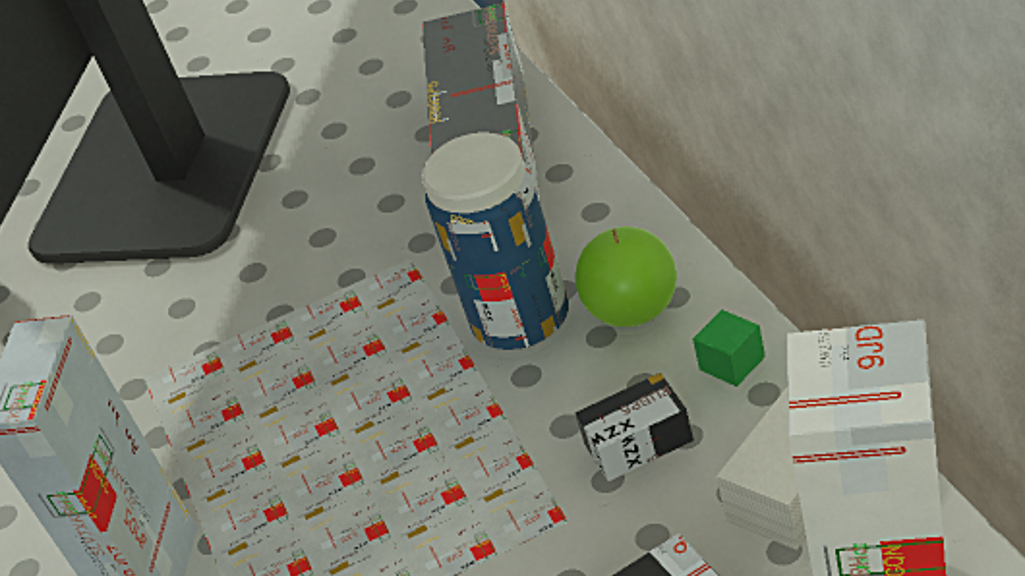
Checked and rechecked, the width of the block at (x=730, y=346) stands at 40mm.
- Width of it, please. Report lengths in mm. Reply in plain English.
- 40mm
